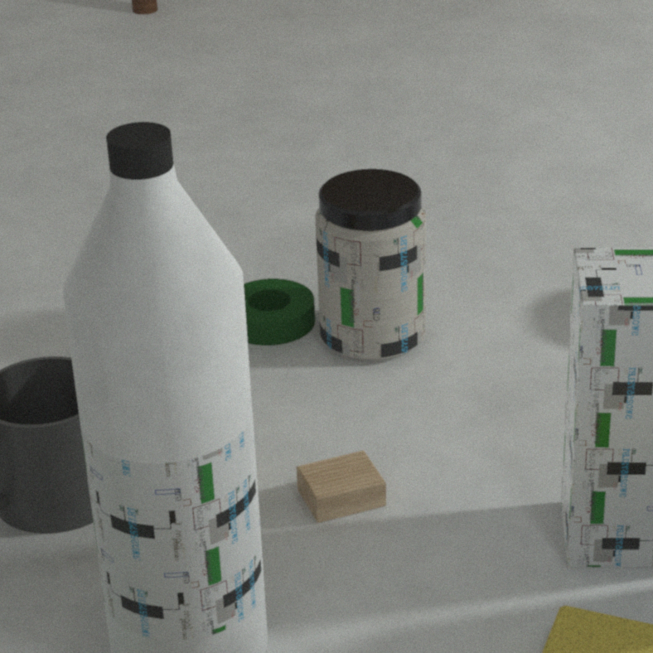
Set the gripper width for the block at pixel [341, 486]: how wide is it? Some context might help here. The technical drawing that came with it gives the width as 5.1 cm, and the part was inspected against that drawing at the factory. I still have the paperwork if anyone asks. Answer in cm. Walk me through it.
Actual size ≈ 5.1 cm (your figure)
So the width is 5.1 cm.
